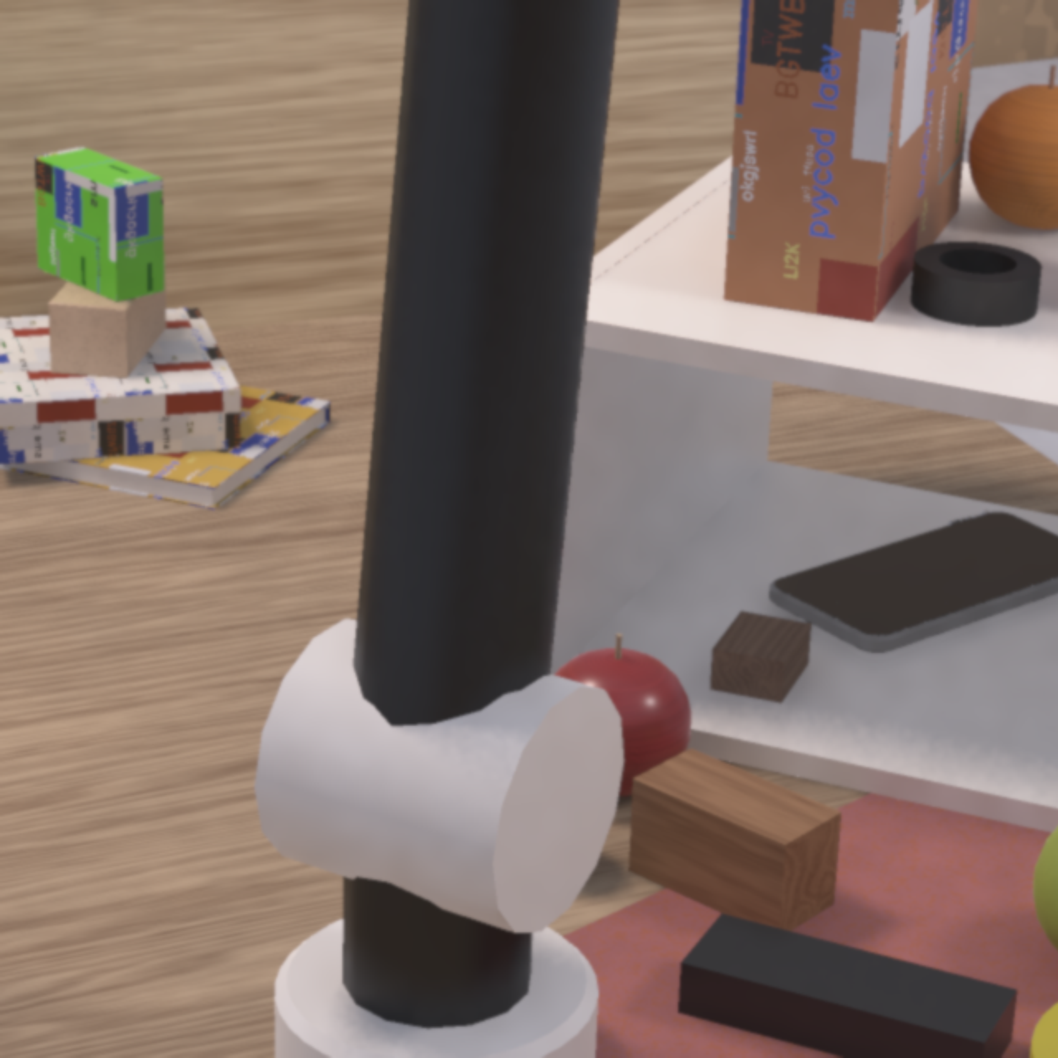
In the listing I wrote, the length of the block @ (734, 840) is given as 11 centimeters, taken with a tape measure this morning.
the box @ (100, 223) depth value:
195.3 centimeters
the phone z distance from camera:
184.4 centimeters
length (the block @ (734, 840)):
11 centimeters
